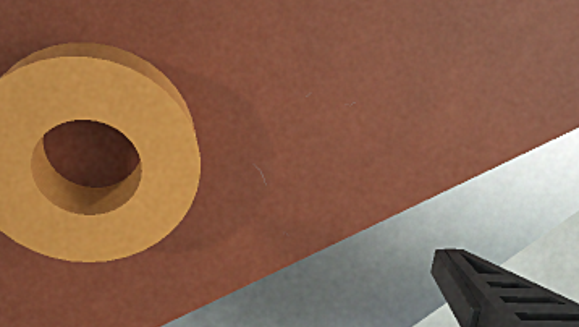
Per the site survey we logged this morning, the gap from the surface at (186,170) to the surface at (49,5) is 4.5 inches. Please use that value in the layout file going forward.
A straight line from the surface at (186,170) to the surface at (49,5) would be 4.5 inches long.
